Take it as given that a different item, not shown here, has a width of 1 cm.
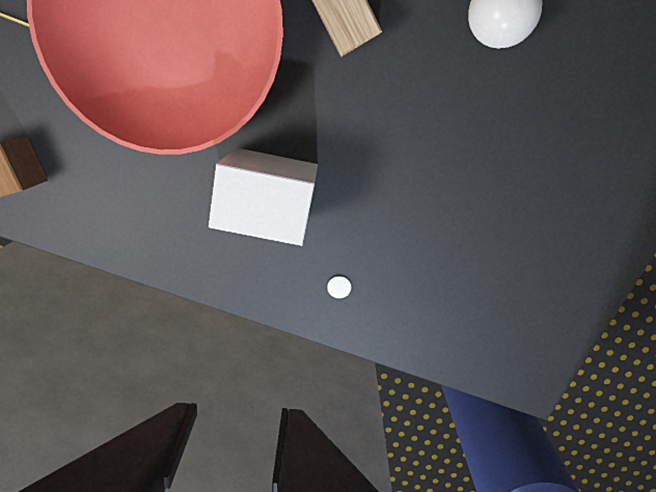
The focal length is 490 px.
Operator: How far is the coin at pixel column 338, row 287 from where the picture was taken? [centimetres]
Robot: Roughly 39.5 cm
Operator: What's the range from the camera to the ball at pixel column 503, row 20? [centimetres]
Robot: Roughly 29.2 cm
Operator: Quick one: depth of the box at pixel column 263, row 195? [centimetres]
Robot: Roughly 30.5 cm
